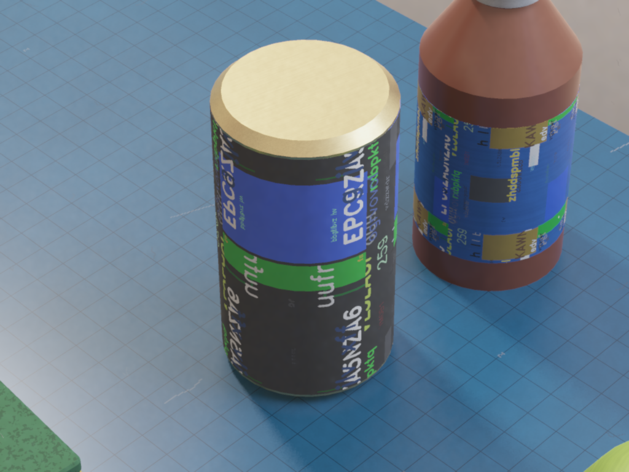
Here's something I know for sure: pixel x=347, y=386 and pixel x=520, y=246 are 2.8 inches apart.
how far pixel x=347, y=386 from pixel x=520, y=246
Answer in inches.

I get 2.8 inches.

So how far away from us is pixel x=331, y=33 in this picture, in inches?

26.7 inches from the camera.

